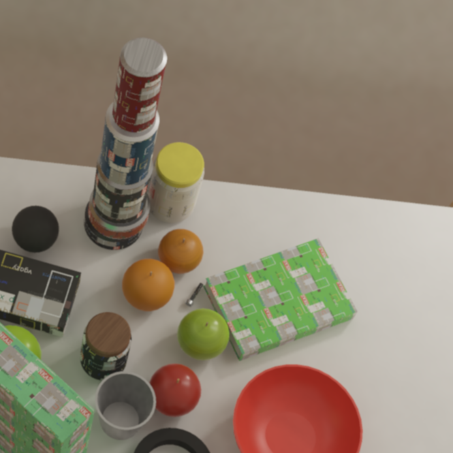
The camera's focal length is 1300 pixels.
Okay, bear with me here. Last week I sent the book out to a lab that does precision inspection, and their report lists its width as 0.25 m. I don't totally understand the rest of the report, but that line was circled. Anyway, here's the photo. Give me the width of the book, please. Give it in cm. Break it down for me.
True size = 25.0 cm (as stated)
There's nothing to calculate: the width is 25.0 cm.
